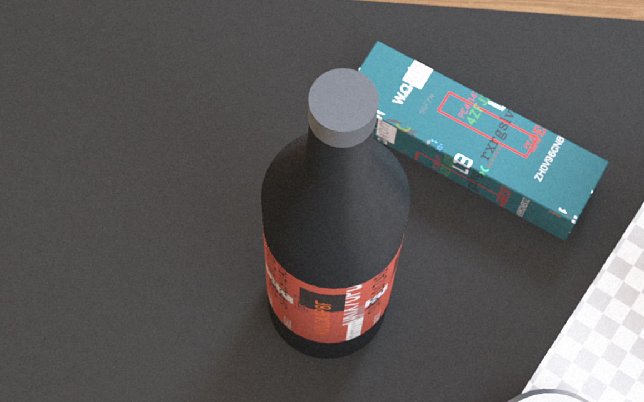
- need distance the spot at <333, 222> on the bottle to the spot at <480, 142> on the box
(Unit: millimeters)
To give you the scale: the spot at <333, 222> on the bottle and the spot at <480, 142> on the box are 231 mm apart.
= 231
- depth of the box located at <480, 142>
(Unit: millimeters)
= 813
